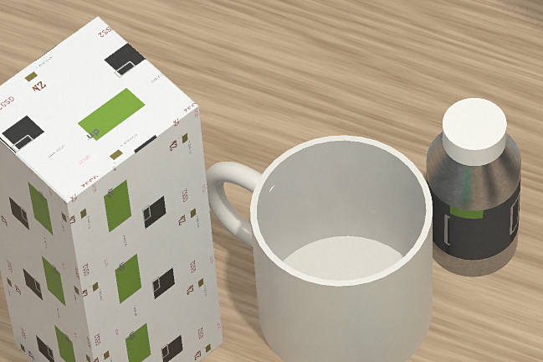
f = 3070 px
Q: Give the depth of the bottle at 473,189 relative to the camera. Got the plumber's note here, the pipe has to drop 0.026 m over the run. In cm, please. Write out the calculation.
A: Physical span: about 4.3 cm
Endpoints: (428, 187), (519, 187)
Apparent span = 519 - 428 = 91 px
Distance from the camera = focal length * physical span / apparent span = 3070 * 4.3 / 91 = 145.1 cm
